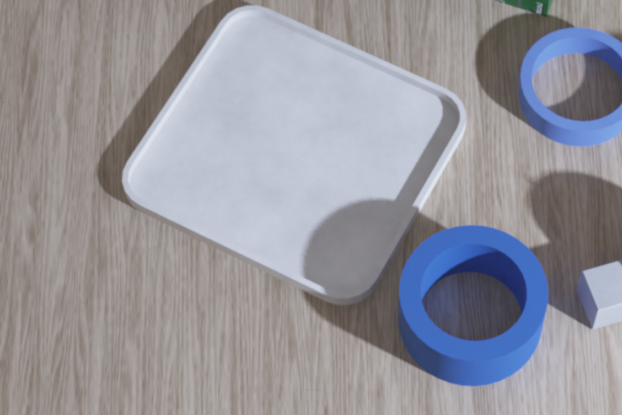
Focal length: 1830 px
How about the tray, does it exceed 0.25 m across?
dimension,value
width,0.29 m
Yes
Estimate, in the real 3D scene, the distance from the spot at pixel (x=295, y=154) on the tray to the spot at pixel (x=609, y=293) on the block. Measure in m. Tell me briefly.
0.36 m
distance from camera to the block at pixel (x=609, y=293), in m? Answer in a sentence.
It's 1.77 m away.
